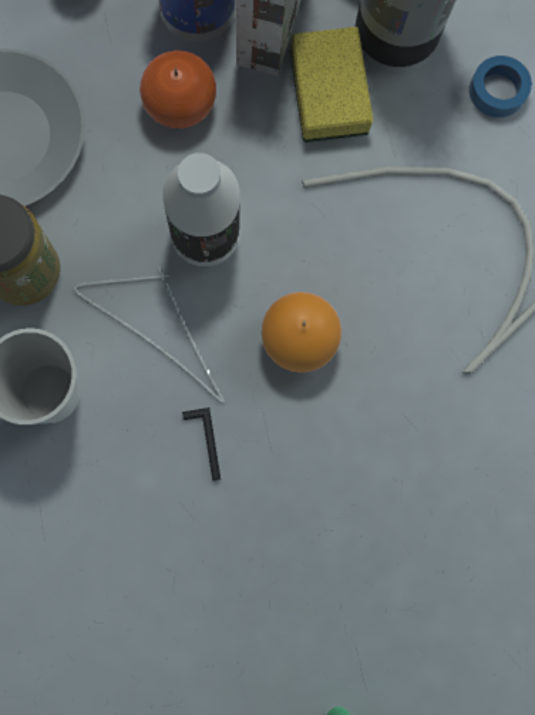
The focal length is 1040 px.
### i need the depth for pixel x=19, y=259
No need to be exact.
Roughly 0.75 m

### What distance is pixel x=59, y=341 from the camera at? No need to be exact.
Roughly 0.76 m

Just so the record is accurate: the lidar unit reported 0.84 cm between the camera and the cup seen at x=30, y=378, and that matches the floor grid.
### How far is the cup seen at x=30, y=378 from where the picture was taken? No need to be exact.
It looks closer to 0.84 m, so I'd double-check that 0.84 cm.

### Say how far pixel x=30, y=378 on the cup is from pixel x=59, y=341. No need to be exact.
Roughly 0.1 m

